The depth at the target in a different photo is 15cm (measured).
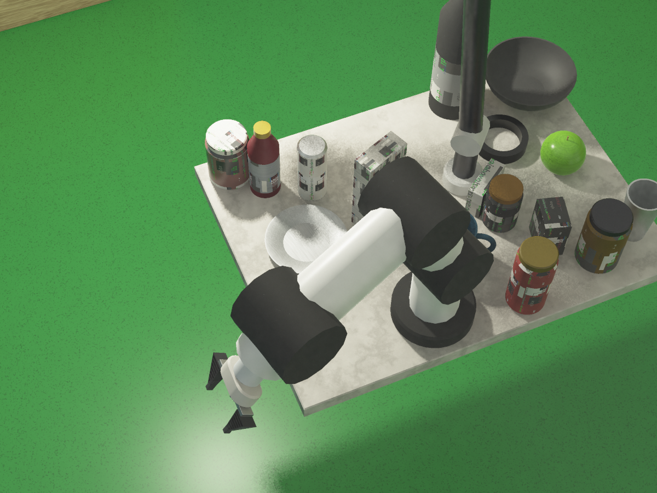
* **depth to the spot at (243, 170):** 202cm.
